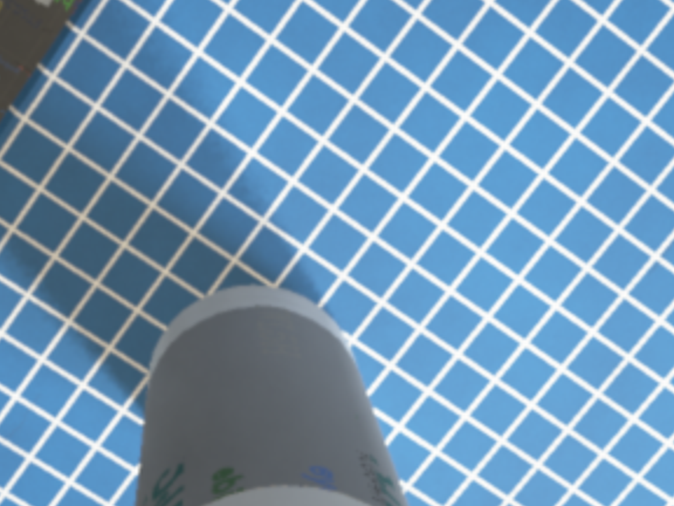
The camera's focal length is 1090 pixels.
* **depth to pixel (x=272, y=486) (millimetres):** 175
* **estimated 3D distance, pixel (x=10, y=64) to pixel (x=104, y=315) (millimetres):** 701
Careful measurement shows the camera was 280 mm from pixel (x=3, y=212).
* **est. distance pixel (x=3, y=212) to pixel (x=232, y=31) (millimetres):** 77
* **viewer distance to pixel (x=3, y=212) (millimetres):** 280
